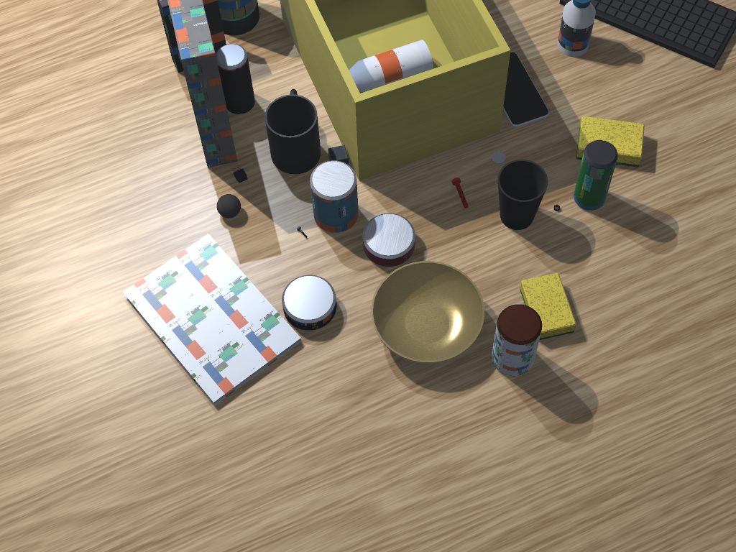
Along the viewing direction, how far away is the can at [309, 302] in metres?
Approximately 1.91 m

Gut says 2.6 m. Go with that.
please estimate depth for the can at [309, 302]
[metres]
Approximately 1.91 m

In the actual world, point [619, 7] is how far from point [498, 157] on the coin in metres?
Approximately 0.39 m

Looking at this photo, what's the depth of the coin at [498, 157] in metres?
Approximately 2.07 m

